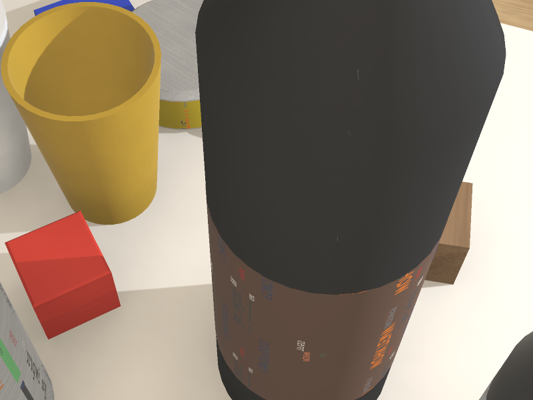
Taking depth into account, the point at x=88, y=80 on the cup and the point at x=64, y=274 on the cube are 10.8 cm apart.
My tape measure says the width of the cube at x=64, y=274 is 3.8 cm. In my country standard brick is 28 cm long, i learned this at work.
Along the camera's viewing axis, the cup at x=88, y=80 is 43.5 cm out.
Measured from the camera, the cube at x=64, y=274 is 39.6 cm away.
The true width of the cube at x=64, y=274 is 3.8 cm.
